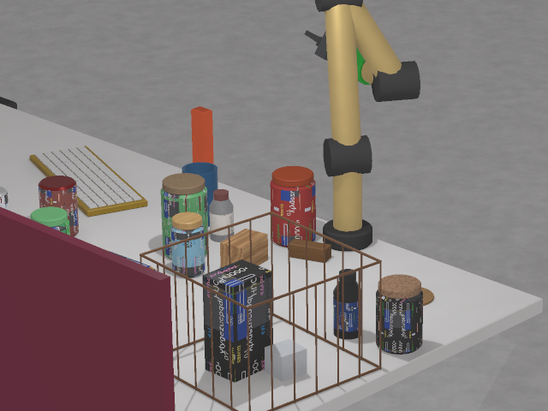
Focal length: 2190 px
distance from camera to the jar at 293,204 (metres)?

Approx. 4.19m.

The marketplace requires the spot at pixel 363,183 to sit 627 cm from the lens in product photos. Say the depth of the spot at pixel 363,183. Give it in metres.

Approx. 6.52m.

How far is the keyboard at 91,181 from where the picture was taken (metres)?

Approx. 4.53m.

